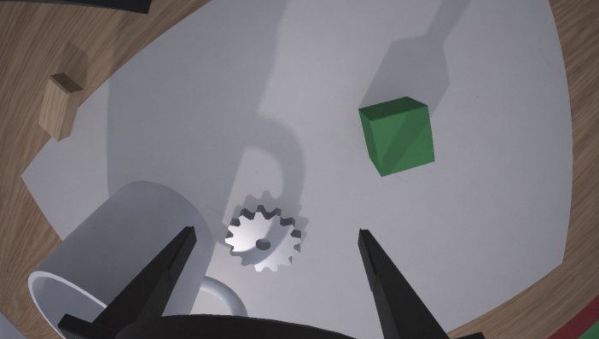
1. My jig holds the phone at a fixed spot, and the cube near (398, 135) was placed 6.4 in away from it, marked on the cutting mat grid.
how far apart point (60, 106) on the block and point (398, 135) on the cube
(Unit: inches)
10.3
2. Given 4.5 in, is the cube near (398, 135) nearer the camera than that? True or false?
false
